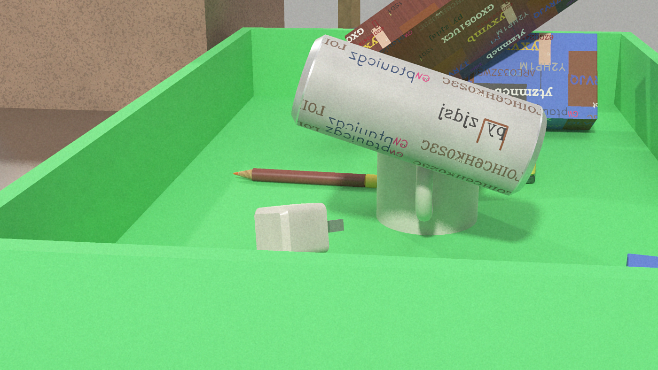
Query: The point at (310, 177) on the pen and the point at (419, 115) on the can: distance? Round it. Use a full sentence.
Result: The 3D distance between the point at (310, 177) on the pen and the point at (419, 115) on the can comes to 8 inches.
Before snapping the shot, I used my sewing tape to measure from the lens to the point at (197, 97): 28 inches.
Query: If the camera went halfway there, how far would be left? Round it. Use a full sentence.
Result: It works out to 14 inches.
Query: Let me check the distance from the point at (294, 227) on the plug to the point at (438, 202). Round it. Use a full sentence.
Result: Measured in 3D, the distance from the point at (294, 227) on the plug to the point at (438, 202) is 6 inches.
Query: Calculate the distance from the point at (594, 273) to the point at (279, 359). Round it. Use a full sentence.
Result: The 3D distance between the point at (594, 273) and the point at (279, 359) comes to 5 inches.
